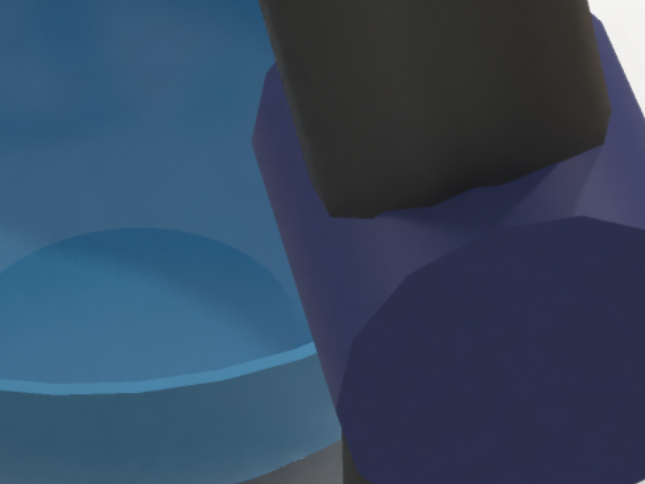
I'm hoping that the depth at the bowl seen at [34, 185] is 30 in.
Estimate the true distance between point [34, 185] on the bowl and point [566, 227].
approx. 13.4 in
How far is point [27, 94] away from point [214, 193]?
approx. 1.8 in
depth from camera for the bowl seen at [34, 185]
approx. 32.5 in
